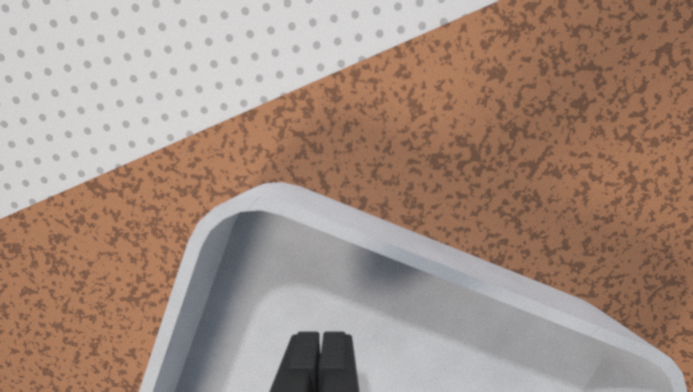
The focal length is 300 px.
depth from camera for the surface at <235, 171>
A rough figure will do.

13 cm.

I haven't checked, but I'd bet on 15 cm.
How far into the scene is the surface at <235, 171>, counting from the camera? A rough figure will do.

13 cm.

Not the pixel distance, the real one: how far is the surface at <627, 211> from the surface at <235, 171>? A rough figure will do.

17 cm.

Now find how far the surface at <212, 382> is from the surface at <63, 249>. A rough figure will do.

9 cm.

